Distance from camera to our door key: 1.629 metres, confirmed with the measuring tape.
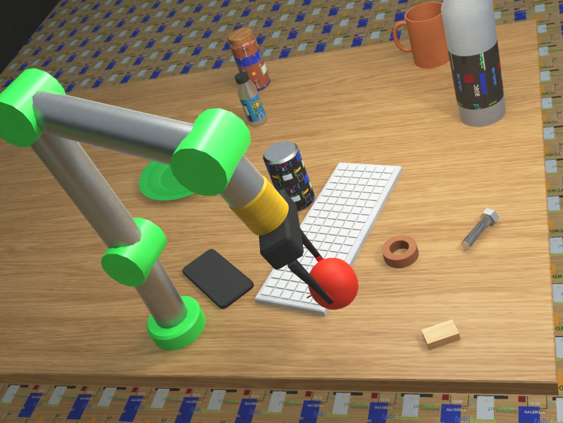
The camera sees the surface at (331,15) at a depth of 3.438 metres.
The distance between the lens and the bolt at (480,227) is 1.134 metres.
